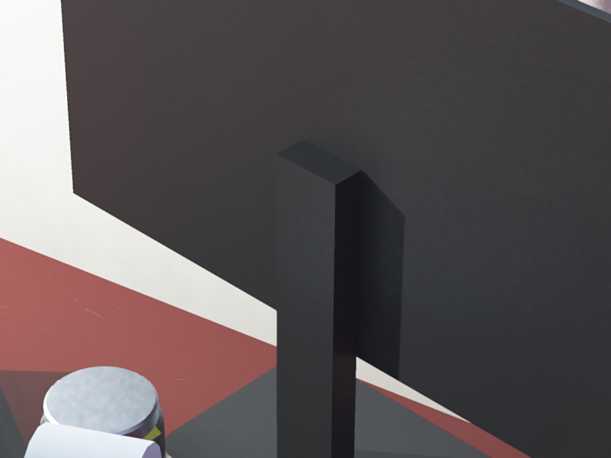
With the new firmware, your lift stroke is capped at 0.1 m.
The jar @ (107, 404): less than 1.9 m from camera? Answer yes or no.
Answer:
Yes.
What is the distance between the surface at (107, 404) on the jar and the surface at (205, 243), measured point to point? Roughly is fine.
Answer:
0.2 m.
